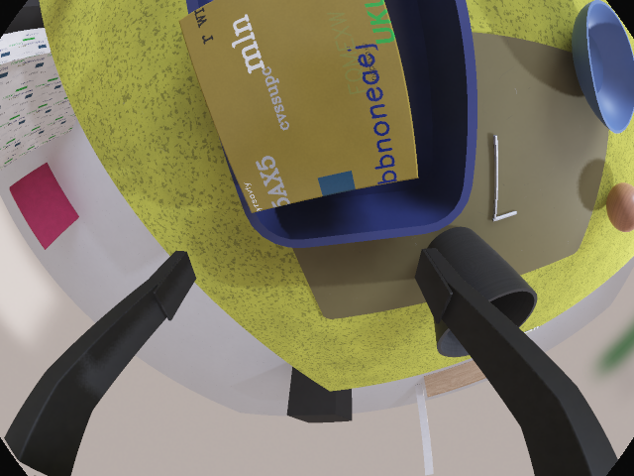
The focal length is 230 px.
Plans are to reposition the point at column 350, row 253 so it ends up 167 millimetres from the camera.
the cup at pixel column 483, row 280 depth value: 122 millimetres
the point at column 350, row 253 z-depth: 205 millimetres
